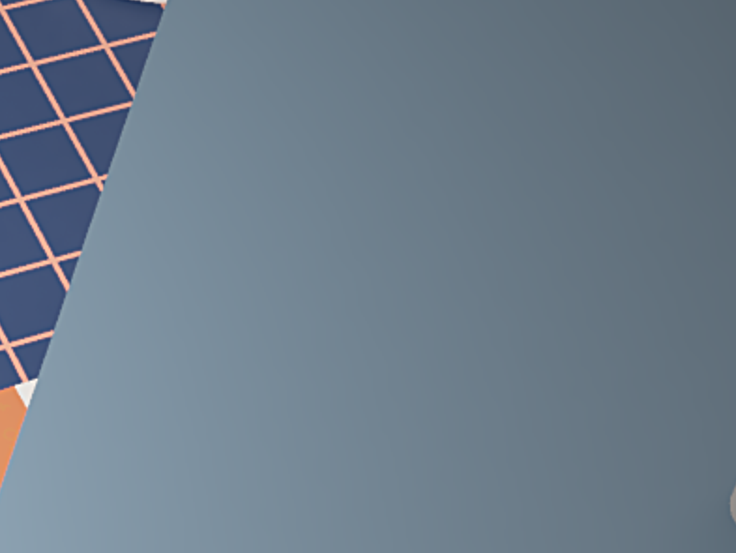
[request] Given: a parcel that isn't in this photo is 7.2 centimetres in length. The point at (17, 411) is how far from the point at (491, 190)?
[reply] 29 centimetres
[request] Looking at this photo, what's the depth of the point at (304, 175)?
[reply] 85.5 centimetres
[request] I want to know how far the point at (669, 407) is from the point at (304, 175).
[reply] 12.4 centimetres
